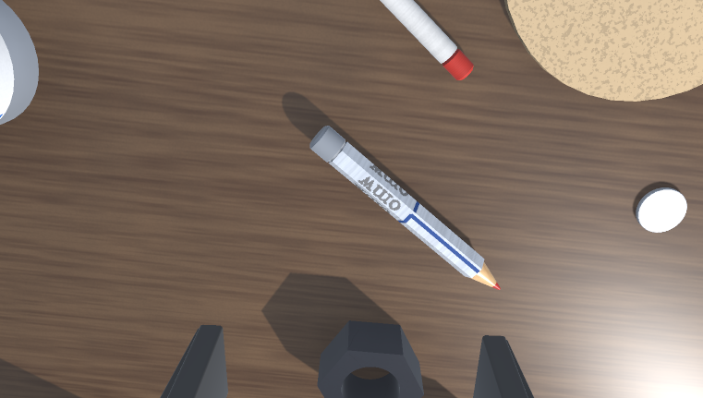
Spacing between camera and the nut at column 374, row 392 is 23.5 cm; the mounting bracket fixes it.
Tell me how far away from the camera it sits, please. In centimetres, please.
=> 23.5 cm
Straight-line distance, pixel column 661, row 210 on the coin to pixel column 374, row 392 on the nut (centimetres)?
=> 14 cm
